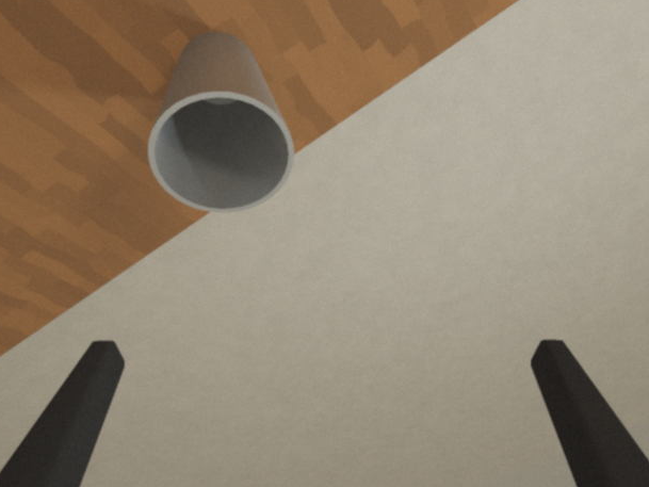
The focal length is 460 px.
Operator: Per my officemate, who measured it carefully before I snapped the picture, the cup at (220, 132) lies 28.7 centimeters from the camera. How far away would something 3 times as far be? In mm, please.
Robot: 861 mm
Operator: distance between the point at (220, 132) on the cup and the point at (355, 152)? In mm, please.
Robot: 1002 mm
